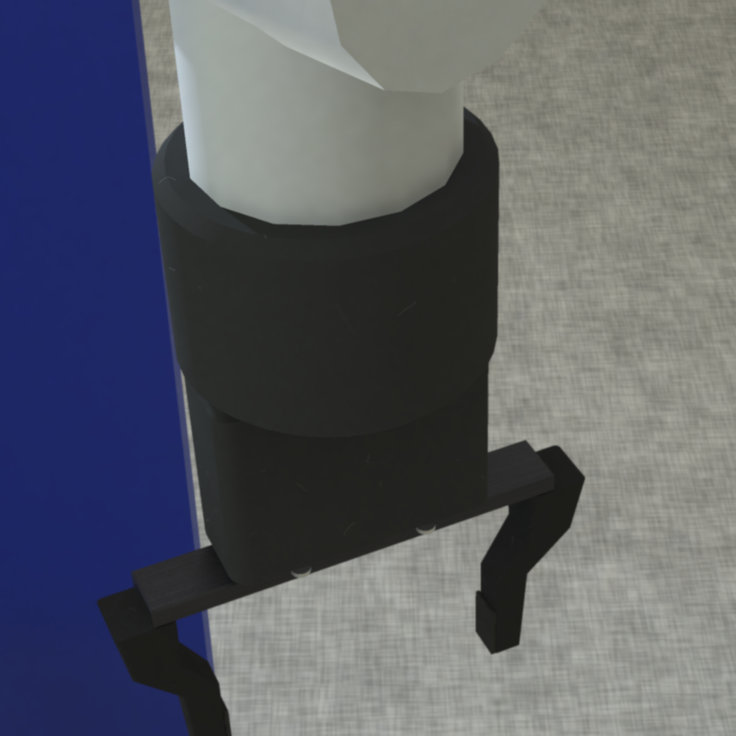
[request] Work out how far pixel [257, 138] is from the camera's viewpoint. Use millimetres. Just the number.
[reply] 331
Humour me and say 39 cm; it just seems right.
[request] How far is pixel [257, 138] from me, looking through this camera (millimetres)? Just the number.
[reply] 331
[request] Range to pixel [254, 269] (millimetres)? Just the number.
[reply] 341
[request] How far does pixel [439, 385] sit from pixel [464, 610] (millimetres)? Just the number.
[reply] 1708
